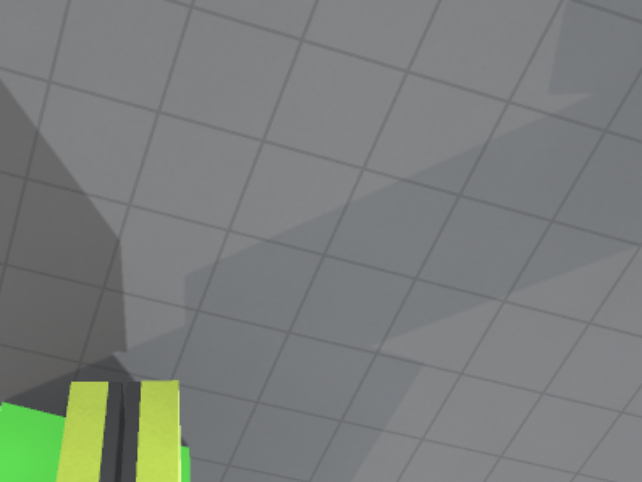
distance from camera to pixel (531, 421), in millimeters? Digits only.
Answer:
177
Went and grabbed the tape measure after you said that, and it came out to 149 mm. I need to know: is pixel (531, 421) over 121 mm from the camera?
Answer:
Yes
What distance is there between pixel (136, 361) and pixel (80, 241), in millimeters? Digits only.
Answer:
21
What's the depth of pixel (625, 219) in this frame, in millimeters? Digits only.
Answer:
132
